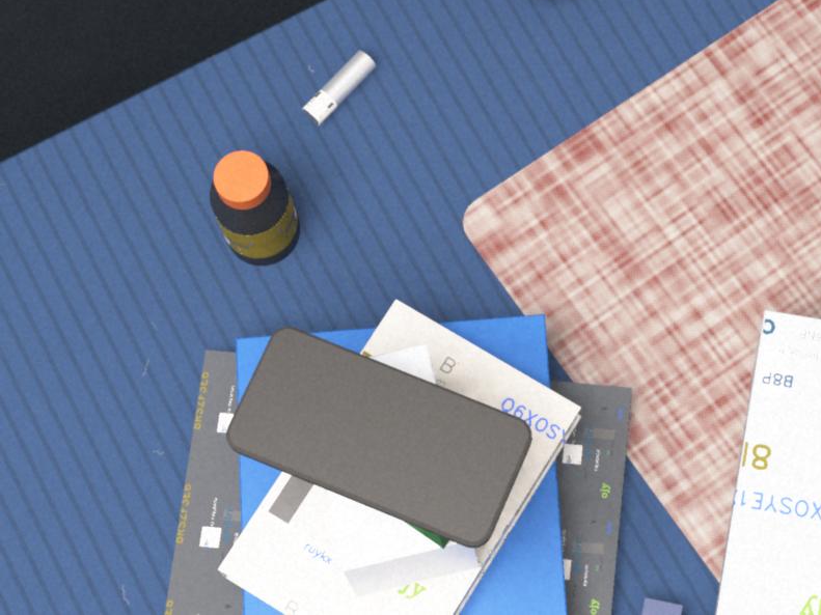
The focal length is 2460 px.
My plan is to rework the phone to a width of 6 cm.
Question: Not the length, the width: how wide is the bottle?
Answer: roughly 4 cm

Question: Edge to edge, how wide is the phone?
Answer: roughly 7 cm

